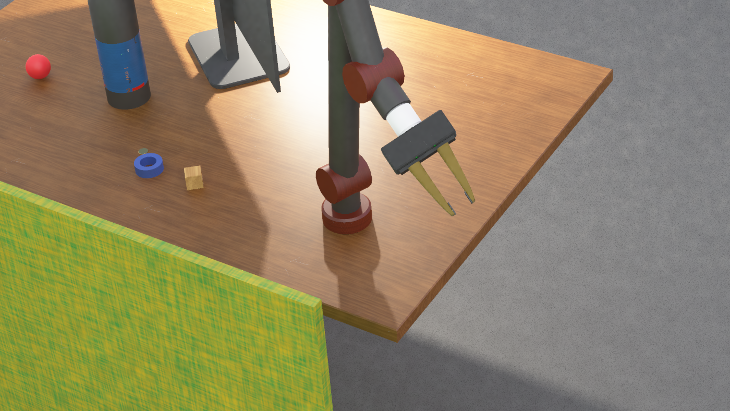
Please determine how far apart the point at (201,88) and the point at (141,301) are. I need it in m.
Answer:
Straight line: 0.77 m.
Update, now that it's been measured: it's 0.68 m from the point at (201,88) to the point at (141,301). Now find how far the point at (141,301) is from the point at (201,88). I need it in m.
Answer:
It's 0.68 m, as stated.
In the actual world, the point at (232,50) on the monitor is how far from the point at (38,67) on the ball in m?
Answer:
0.35 m
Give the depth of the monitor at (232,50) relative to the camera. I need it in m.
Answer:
That's 2.77 m.
